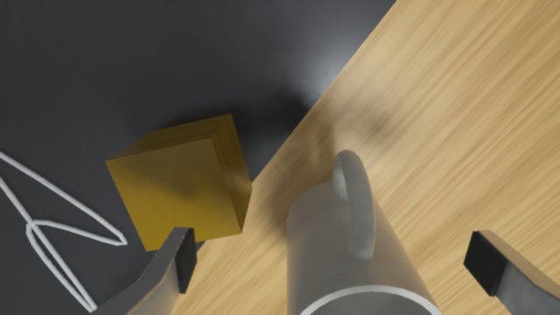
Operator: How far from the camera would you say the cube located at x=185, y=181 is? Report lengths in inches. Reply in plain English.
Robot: The range from the camera to the cube located at x=185, y=181 is 5.6in.
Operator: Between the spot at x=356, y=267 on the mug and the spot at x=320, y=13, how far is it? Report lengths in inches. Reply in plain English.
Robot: As the crow flies, the spot at x=356, y=267 on the mug to the spot at x=320, y=13 is 5.1in.
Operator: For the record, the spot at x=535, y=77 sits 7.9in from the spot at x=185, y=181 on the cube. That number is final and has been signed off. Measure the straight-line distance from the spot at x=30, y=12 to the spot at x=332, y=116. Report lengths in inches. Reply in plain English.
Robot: Taking depth into account, the spot at x=30, y=12 and the spot at x=332, y=116 are 7.1in apart.
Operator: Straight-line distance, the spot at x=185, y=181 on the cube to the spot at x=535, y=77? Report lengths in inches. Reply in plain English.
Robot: From the spot at x=185, y=181 on the cube to the spot at x=535, y=77 it is 7.9in.
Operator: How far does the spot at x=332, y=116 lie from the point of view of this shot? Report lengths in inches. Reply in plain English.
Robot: Seen from the camera, the spot at x=332, y=116 lies at a depth of 7.1in.
